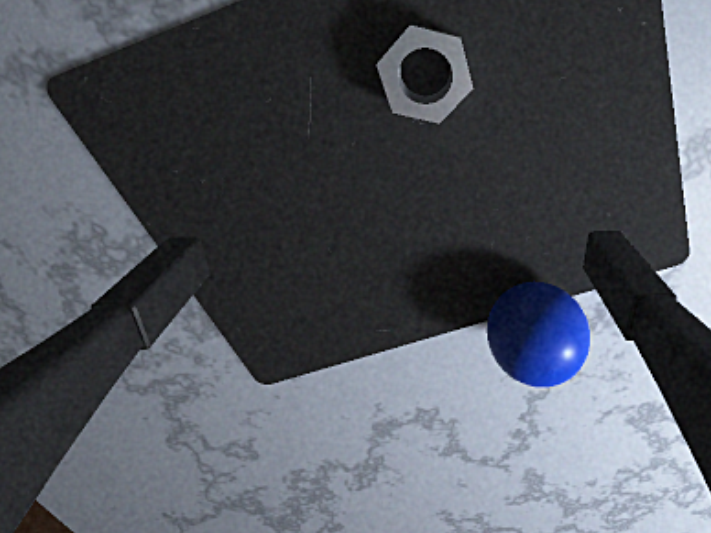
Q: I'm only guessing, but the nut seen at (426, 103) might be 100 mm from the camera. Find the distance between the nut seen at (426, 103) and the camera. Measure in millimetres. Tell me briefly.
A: 180 mm or so.
